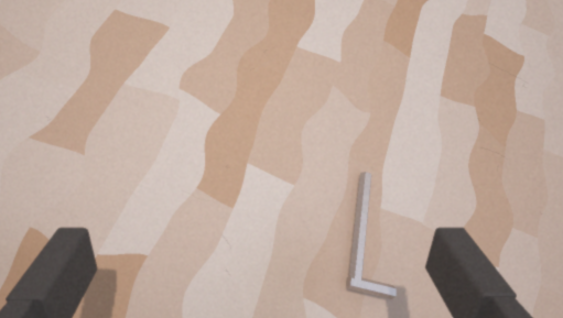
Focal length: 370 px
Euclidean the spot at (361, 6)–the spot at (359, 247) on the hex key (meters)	0.13
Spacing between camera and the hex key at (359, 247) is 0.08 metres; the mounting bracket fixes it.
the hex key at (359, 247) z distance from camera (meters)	0.08
